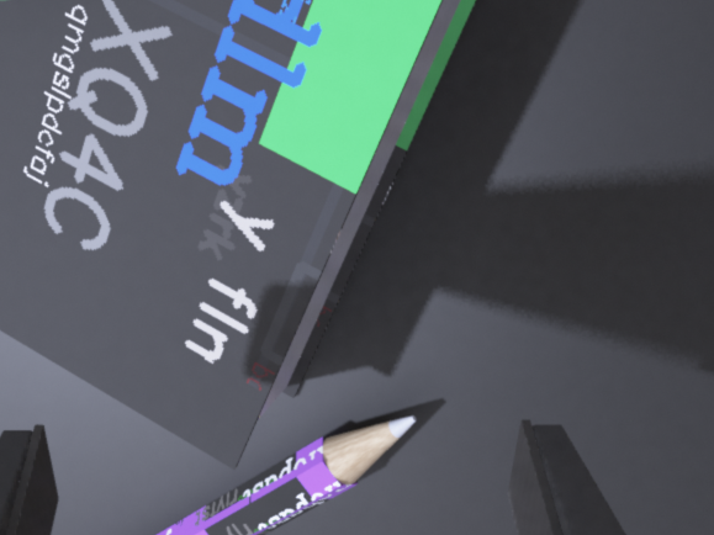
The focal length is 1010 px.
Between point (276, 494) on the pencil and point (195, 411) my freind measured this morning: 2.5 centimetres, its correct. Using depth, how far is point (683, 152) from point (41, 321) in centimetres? approx. 8.5 centimetres
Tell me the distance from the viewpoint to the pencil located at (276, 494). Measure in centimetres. approx. 14.9 centimetres
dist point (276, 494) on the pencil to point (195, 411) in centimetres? 2.5 centimetres
